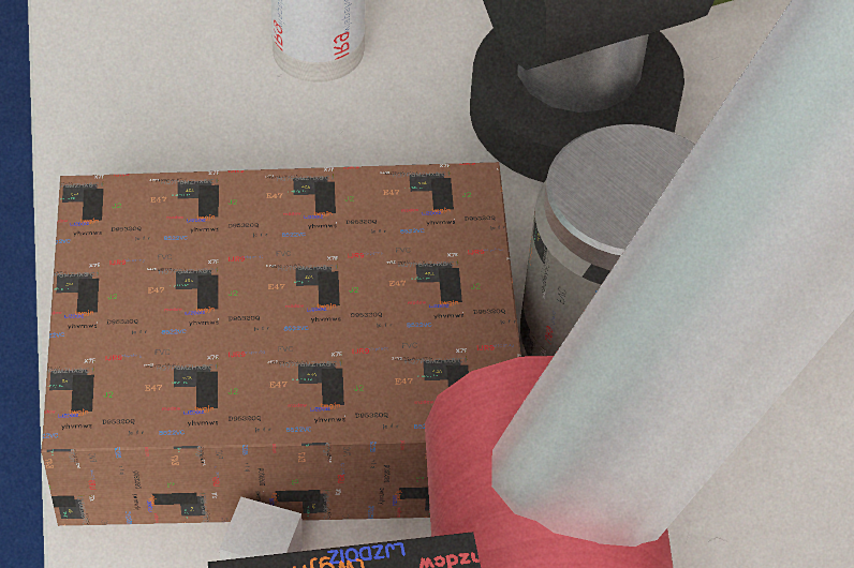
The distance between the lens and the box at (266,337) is 846 millimeters.
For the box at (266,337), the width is 207 millimeters.
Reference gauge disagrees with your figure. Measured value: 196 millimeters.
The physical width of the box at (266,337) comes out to 196 millimeters.
